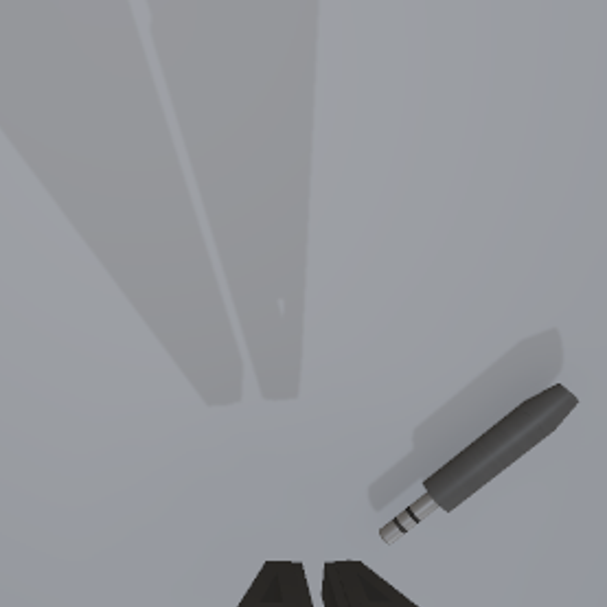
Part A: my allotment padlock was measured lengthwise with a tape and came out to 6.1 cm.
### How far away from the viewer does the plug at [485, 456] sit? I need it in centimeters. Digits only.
11.5

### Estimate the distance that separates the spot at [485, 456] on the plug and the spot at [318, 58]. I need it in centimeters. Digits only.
8

